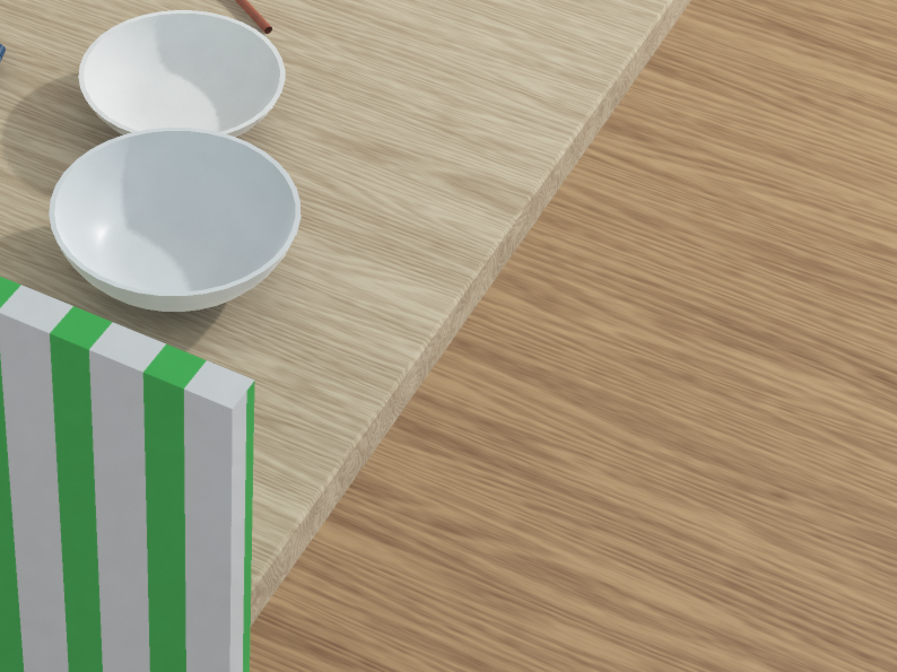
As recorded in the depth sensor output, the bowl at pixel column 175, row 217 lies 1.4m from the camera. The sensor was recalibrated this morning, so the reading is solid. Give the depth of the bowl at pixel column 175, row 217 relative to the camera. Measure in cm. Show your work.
Distance = 140.0 cm (given)
So the depth is 140.0 cm.
